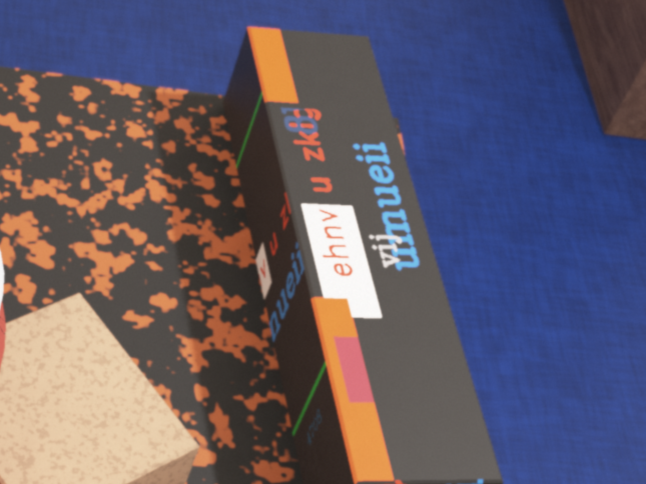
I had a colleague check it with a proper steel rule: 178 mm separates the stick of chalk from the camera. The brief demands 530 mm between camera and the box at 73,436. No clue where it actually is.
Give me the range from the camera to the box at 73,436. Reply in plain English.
The camera is separated from the box at 73,436 by 445 mm.

